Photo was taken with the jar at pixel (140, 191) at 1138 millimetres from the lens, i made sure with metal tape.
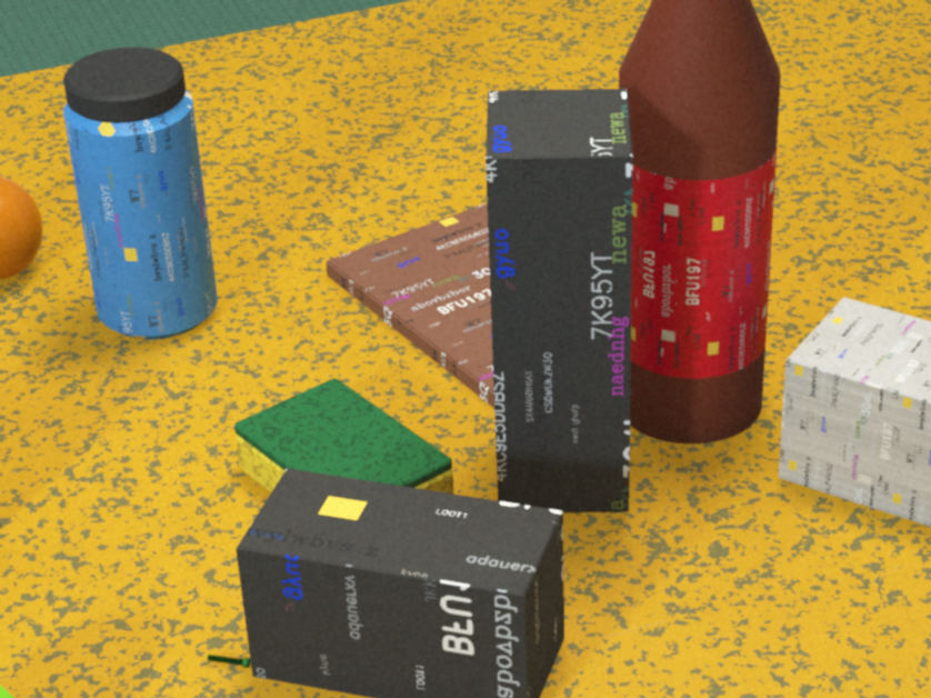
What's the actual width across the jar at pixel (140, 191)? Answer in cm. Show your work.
Distance from the camera ≈ 113.8 cm (from the question)
Opposite edges: (79, 203), (202, 182)
Size in pixels = √((202 − 79)² + (203 − 182)²) = 125 px
Focal length ≈ 2150 px
Actual size = distance from the camera × size in pixels / focal length = 113.8 × 125 / 2150 = 6.6 cm
